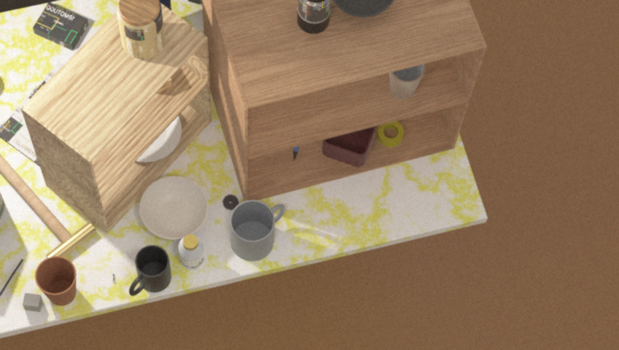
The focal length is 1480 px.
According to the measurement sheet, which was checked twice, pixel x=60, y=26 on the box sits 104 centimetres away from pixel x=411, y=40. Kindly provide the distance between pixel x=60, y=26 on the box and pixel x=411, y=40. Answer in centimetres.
104 centimetres
